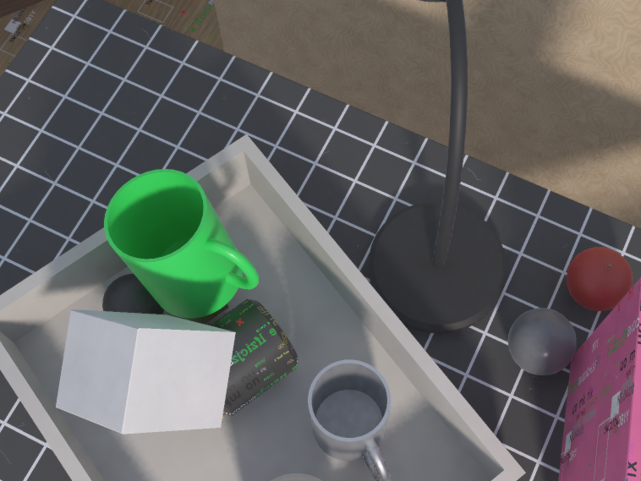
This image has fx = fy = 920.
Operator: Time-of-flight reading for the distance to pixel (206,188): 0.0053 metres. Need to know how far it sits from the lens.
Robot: That 0.0053 metres doesn't fit this picture. I'd estimate 0.887 metres.
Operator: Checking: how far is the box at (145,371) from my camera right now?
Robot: 0.685 metres.
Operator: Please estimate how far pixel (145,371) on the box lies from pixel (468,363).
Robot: 0.325 metres.
